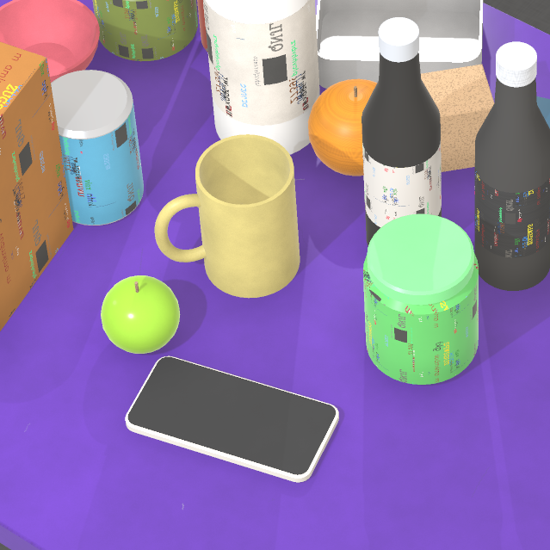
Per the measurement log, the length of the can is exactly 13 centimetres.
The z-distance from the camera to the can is 226 centimetres.
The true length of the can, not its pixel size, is 13 centimetres.
